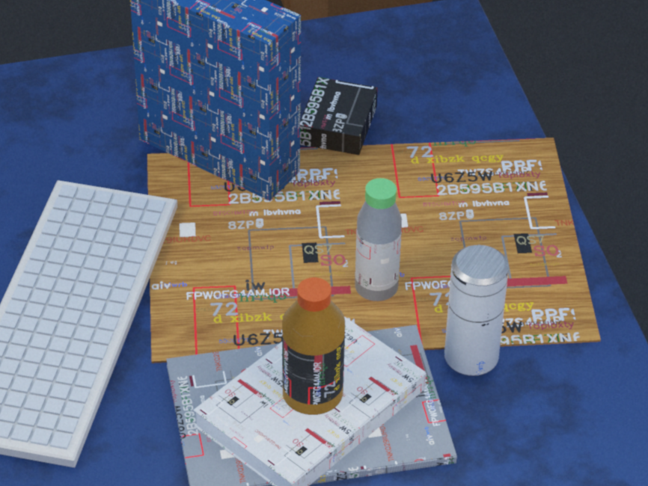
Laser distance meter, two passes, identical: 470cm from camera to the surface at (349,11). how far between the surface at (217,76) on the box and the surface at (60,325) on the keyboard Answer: Approximately 37cm
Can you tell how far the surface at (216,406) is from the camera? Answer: Approximately 233cm
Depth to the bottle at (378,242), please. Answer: Approximately 244cm
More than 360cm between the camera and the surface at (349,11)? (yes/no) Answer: Yes
